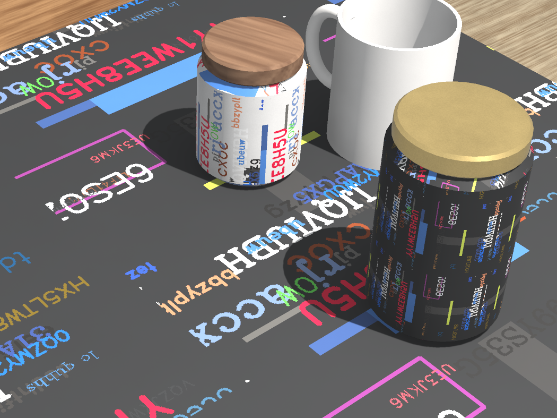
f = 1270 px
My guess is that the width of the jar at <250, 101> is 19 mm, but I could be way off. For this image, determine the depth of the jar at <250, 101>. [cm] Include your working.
True size ≈ 7.4 cm
Edges: (196, 98), (303, 104)
Apparent size = √((303 − 196)² + (104 − 98)²) = 107 px
Distance = focal length × true size / apparent size = 1270 × 7.4 / 107 = 87.8 cm
